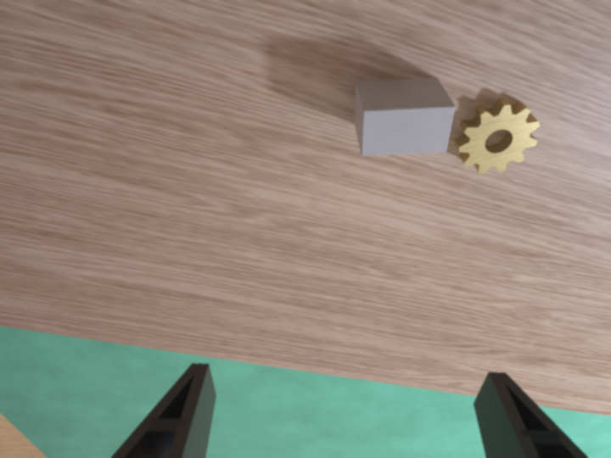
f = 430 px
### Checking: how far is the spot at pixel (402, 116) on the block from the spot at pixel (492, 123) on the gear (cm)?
approx. 5.4 centimeters

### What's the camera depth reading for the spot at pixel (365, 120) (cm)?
approx. 17.2 centimeters

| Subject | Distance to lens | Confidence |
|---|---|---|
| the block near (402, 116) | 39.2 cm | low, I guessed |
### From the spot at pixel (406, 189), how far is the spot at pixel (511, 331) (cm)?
approx. 16.3 centimeters

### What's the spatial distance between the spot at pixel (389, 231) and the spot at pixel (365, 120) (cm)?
approx. 9.4 centimeters

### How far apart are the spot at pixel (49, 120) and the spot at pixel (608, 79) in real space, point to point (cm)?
approx. 25.8 centimeters

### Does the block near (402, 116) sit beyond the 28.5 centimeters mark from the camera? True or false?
false

